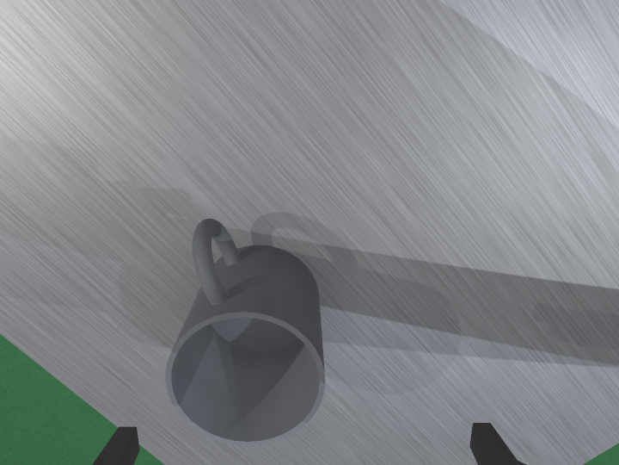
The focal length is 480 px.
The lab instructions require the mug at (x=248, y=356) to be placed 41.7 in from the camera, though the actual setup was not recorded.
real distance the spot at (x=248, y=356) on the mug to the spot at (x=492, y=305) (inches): 6.9
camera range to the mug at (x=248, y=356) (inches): 13.2
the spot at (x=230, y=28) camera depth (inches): 10.9
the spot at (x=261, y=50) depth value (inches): 11.1
